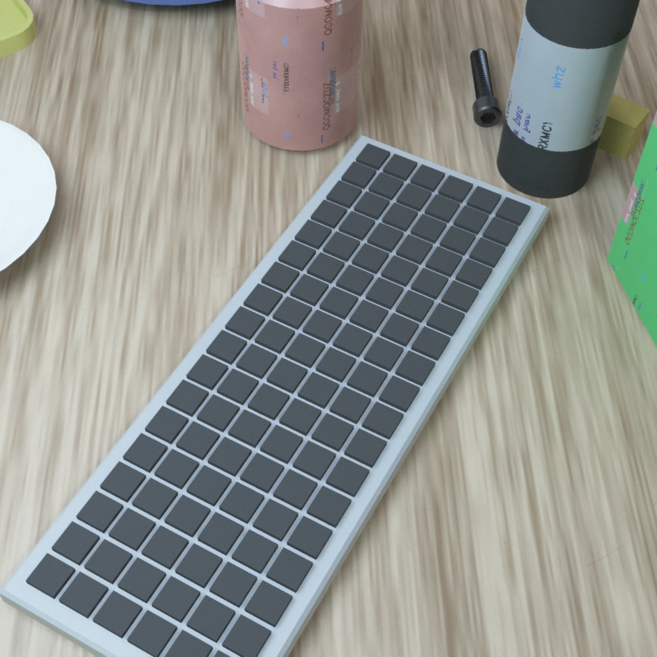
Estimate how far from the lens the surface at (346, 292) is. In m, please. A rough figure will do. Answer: 0.6m
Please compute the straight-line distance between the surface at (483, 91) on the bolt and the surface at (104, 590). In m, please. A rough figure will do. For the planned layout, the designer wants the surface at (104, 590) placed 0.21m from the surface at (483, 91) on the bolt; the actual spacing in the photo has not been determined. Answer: 0.41m
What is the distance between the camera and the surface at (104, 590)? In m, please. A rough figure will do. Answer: 0.49m
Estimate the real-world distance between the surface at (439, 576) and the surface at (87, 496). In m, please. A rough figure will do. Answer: 0.18m
